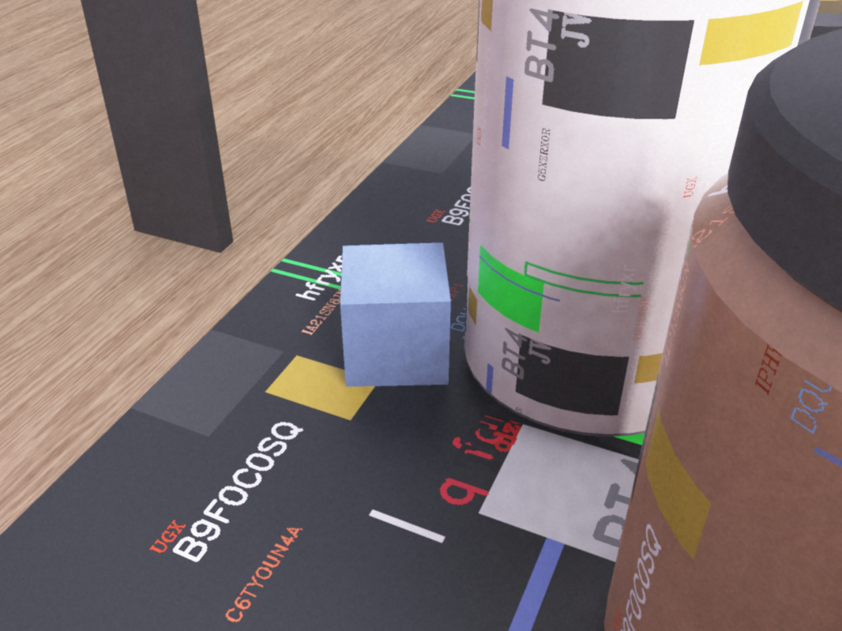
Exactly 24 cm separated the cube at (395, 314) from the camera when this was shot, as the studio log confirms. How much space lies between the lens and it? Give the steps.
Distance from the camera = 24.0 cm (your figure)
No estimate is needed, so the answer is 24.0 cm.
